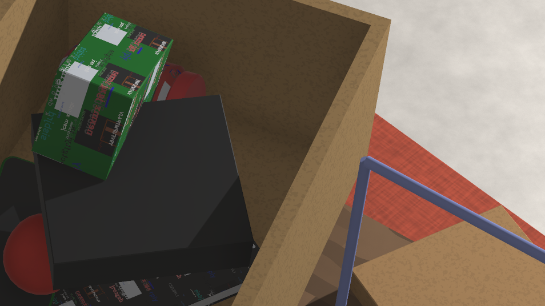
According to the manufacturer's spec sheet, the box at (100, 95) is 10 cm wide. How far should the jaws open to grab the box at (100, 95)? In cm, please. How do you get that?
Actual span ≈ 10.0 cm (as stated)
So the width is 10.0 cm.
